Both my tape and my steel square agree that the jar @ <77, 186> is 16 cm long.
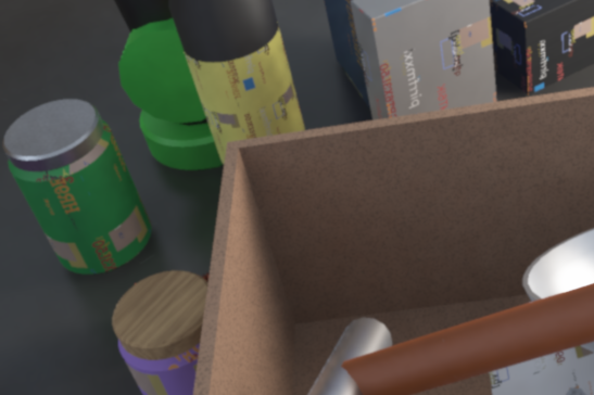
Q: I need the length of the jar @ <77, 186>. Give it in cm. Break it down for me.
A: Real size = 16.0 cm, as given
No estimate is needed, so the answer is 16.0 cm.
